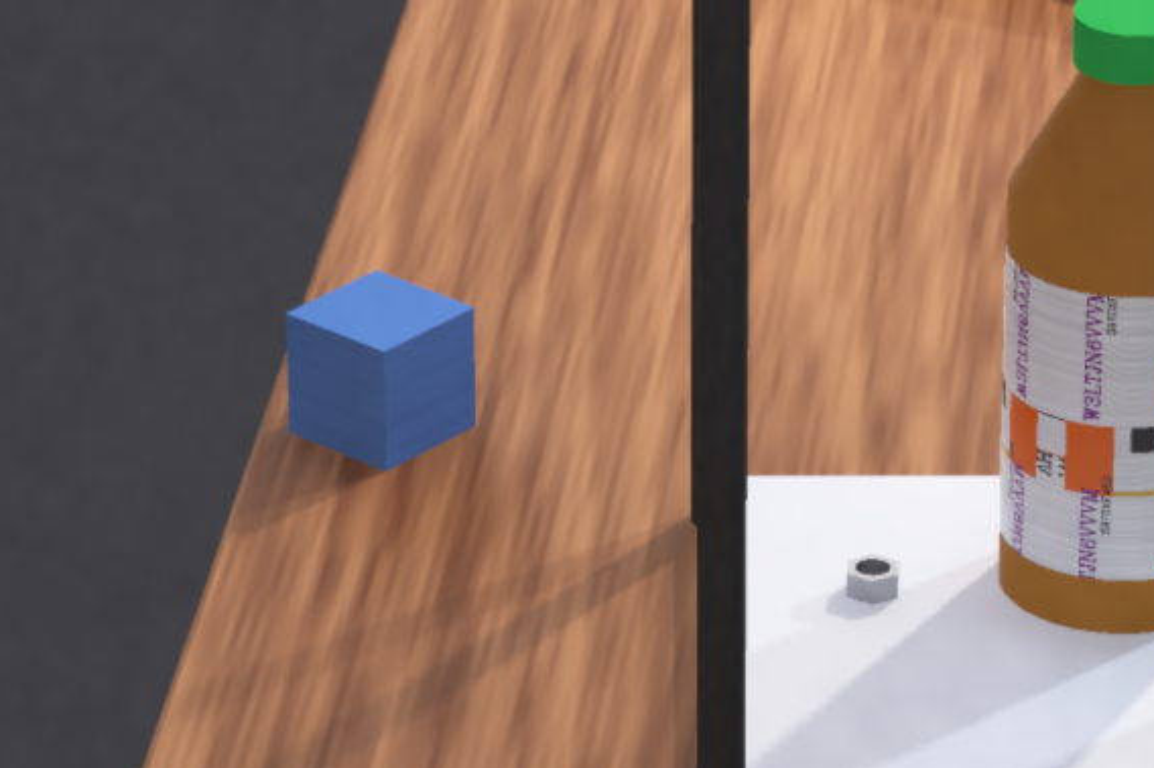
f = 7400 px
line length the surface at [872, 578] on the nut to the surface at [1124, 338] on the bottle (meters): 0.1
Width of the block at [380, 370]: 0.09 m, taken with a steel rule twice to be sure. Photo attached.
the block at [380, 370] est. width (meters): 0.09
